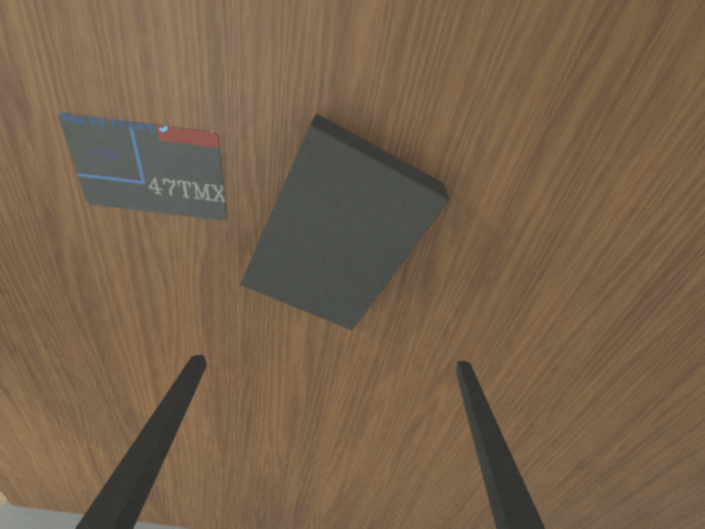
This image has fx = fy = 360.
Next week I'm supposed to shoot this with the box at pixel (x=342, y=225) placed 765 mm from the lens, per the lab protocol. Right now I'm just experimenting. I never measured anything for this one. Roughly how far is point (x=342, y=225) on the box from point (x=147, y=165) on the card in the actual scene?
118 mm

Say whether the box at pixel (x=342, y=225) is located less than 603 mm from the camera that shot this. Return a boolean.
True

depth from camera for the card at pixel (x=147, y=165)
210 mm

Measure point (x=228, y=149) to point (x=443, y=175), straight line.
121 mm

